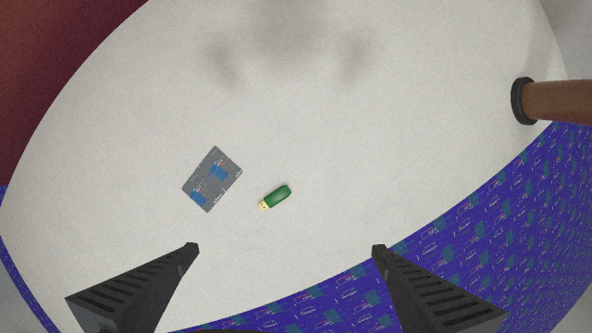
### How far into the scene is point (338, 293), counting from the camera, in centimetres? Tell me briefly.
Roughly 128.7 cm from the viewpoint.

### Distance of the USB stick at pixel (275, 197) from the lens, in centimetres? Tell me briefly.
Roughly 32 cm.

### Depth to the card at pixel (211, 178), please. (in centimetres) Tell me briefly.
Maybe 32.5 cm.

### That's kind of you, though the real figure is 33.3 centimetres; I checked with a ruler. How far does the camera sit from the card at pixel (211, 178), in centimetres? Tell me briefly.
33.3 cm.

